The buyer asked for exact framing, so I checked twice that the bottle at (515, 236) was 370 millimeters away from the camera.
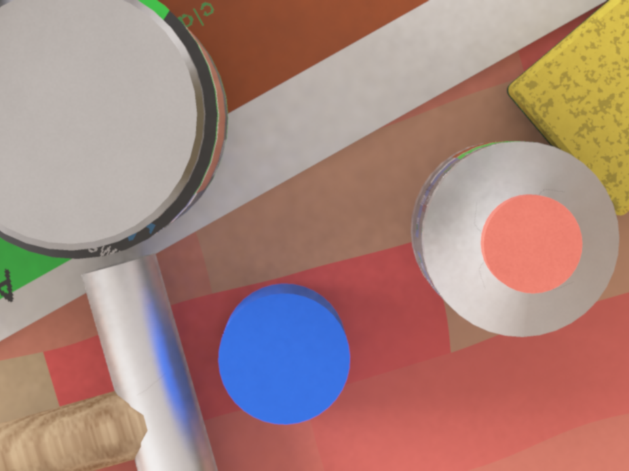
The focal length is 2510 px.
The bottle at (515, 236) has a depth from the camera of 370 millimeters.
